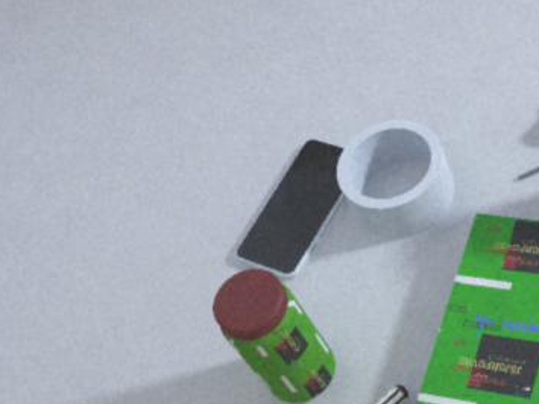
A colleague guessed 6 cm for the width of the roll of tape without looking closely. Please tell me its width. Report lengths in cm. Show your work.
Distance from the camera ≈ 95.2 cm
Endpoints: (346, 199), (445, 159)
Apparent span = √((445 - 346)² + (199 - 159)²) = 107 px
Focal length ≈ 1100 px
Real span = distance from the camera · apparent span / focal length = 95.2 · 107 / 1100 = 9.3 cm
